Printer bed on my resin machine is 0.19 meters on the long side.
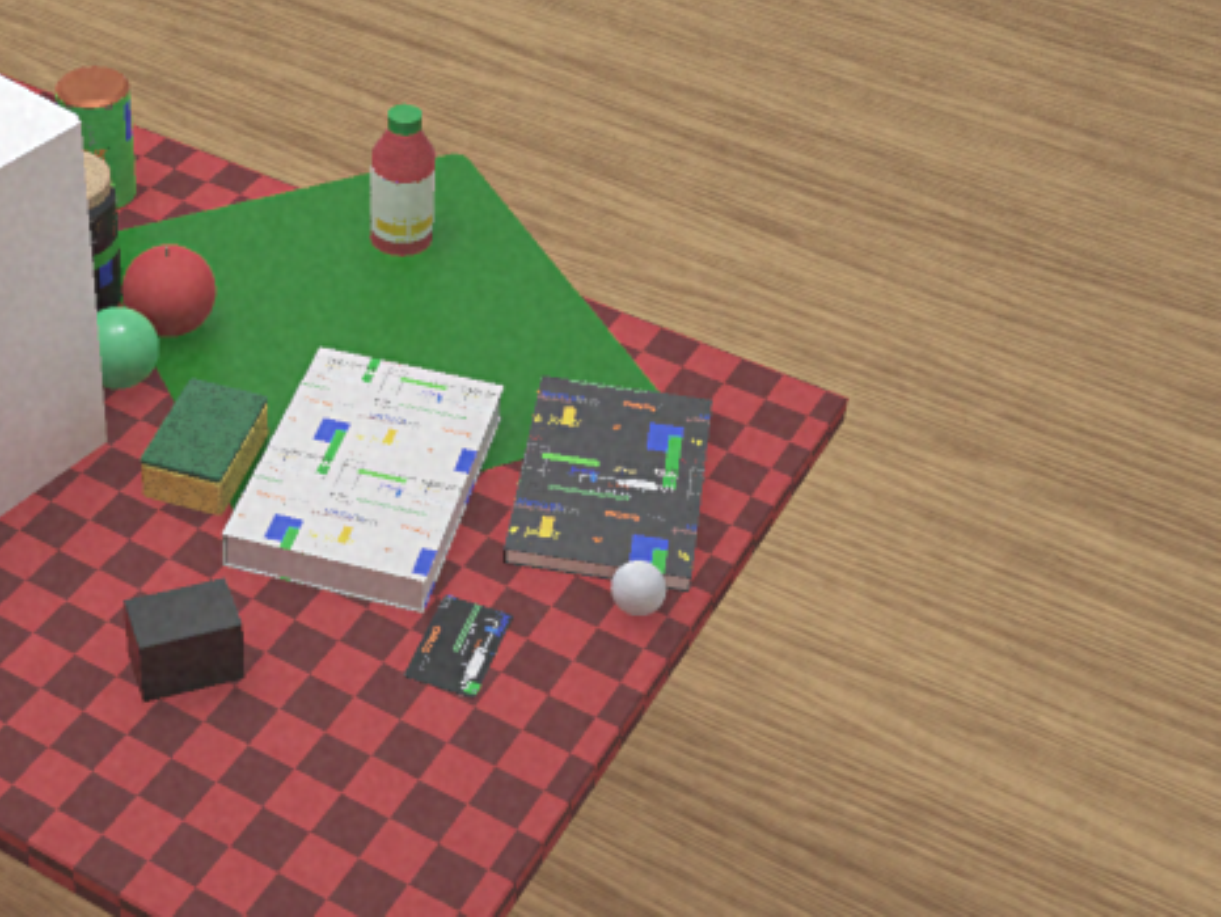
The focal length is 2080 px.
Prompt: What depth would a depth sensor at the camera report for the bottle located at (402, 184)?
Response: 1.81 meters

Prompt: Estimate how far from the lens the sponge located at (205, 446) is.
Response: 1.6 meters

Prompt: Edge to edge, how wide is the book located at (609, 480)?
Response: 0.14 meters

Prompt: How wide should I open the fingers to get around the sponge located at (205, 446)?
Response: 0.07 meters

